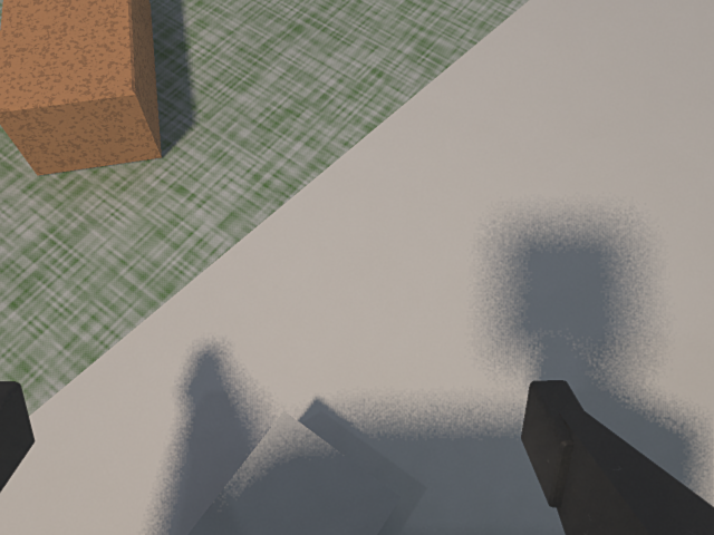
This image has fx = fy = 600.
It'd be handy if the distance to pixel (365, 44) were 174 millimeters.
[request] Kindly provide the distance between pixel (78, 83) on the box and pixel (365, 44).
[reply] Roughly 111 millimeters in a straight line.
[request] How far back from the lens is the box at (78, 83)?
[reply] Approximately 185 millimeters.
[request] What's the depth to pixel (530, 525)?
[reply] Approximately 158 millimeters.
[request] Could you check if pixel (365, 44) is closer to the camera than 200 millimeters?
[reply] no
